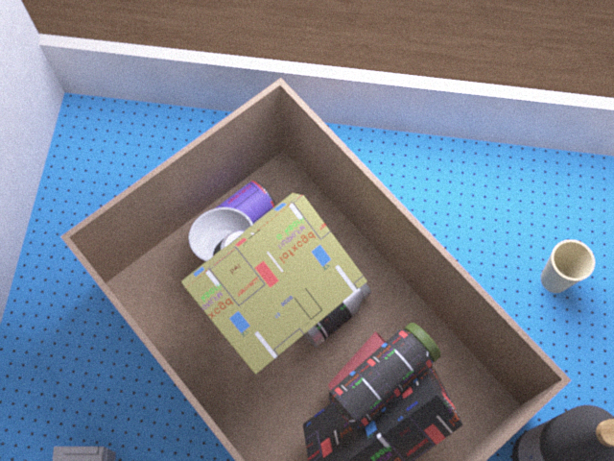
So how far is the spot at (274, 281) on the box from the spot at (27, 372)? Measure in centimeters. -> 46 centimetres.
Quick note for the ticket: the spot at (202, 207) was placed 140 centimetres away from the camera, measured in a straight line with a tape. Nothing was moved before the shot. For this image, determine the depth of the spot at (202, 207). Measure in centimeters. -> 140 centimetres.
